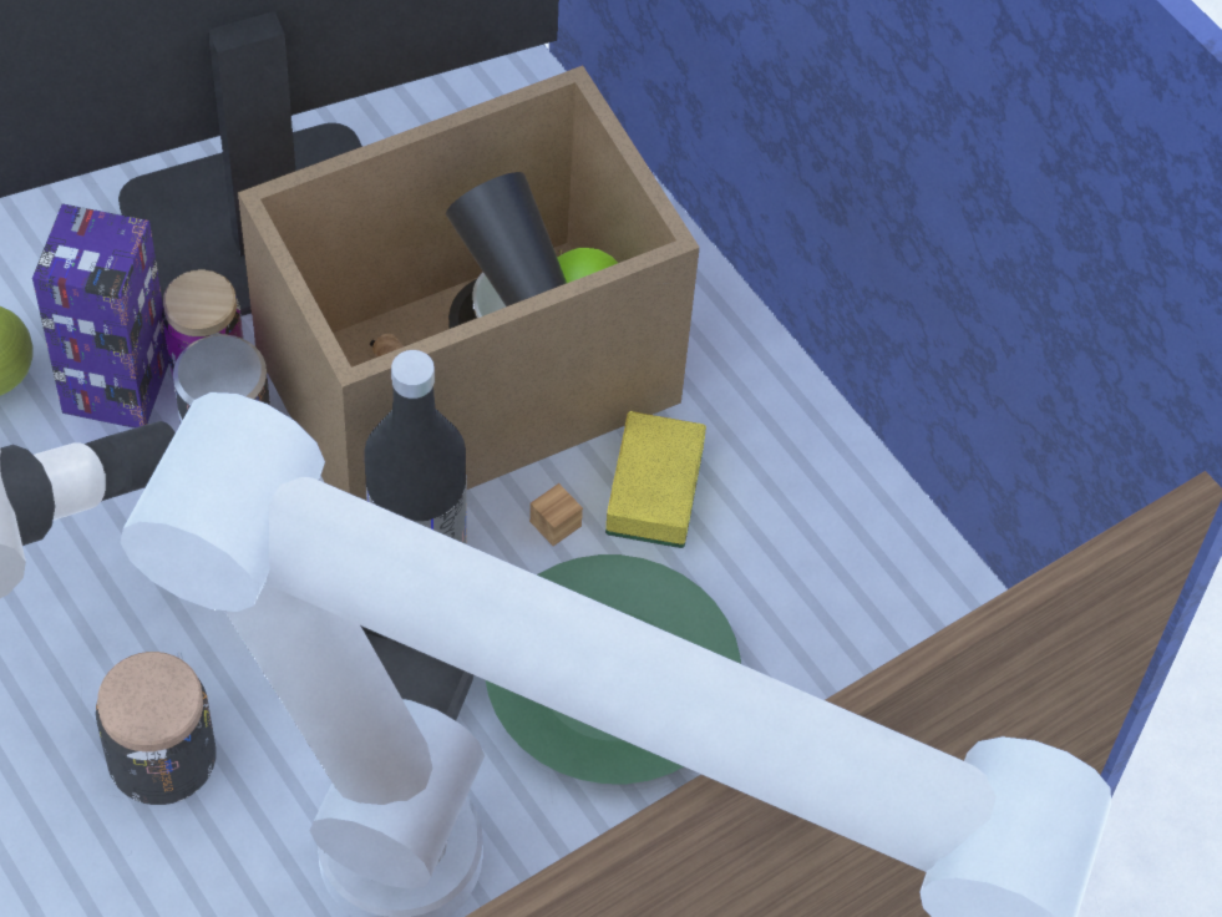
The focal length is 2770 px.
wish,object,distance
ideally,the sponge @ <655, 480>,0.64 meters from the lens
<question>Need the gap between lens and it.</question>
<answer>roughly 2.23 meters</answer>
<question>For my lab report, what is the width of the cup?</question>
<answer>roughly 0.06 meters</answer>
